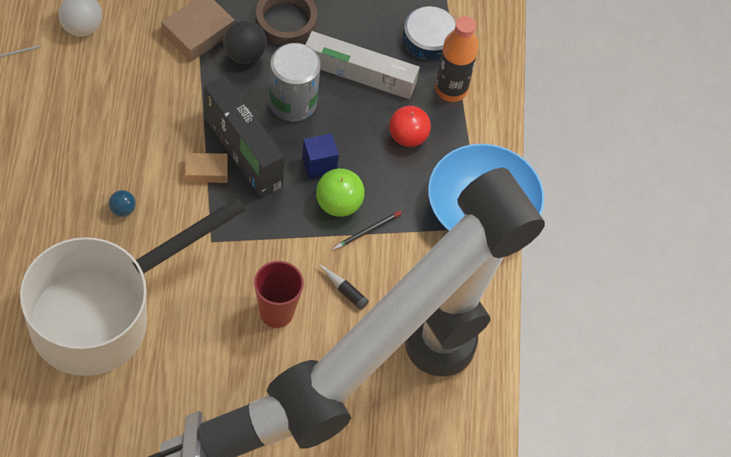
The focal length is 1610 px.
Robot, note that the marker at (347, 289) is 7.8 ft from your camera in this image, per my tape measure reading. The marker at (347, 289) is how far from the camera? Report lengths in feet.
7.8 ft

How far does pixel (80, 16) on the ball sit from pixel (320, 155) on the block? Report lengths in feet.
Roughly 1.5 ft

